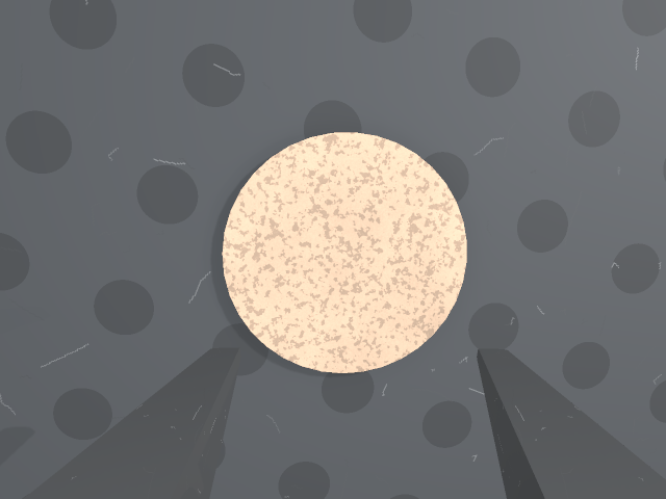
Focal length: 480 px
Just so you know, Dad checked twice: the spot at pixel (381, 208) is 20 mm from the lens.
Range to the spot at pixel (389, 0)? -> 19.2 centimetres
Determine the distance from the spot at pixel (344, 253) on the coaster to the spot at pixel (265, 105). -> 6.8 centimetres
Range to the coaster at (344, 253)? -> 20.4 centimetres
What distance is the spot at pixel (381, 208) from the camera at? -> Roughly 20.1 centimetres. The 20 mm figure must have the wrong number or unit.
